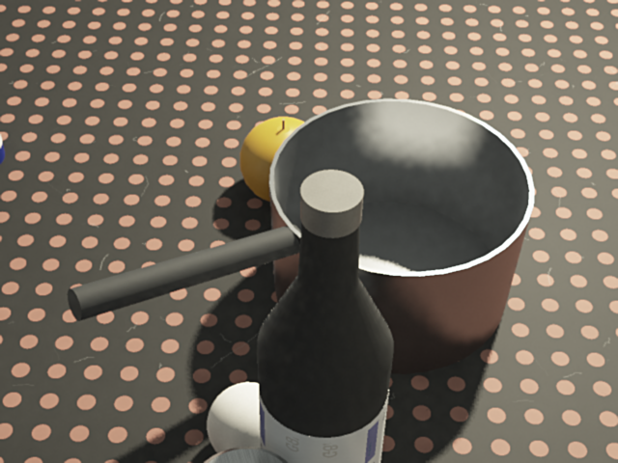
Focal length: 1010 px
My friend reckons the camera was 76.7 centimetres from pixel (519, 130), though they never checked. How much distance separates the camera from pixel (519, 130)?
The depth is 99.6 centimetres.
